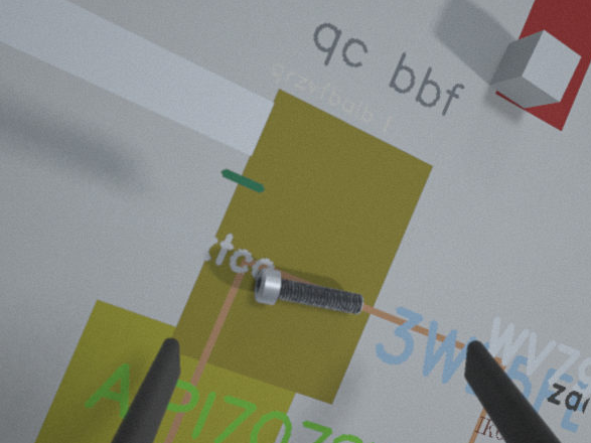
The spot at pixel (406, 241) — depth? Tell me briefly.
Around 197 mm.
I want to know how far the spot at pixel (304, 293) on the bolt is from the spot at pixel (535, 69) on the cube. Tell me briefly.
roughly 118 mm
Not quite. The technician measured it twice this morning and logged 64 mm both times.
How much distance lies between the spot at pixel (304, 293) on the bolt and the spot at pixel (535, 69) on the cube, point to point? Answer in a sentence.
I get 64 mm.
